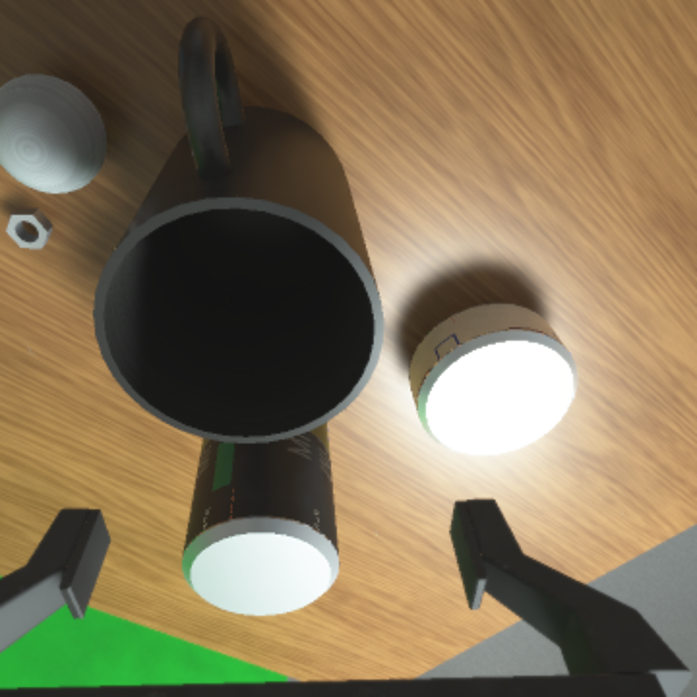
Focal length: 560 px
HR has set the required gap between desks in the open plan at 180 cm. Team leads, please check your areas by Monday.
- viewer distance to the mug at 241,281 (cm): 28
